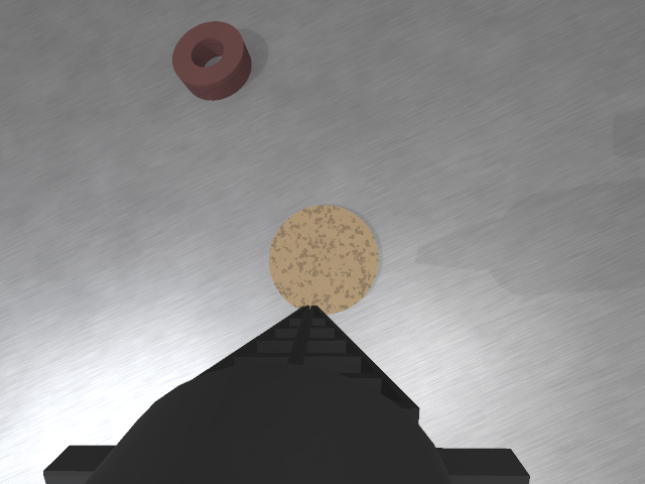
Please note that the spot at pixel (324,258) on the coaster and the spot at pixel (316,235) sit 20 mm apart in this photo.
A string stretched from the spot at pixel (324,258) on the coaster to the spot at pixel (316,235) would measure 20 mm.
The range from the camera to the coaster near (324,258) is 206 mm.
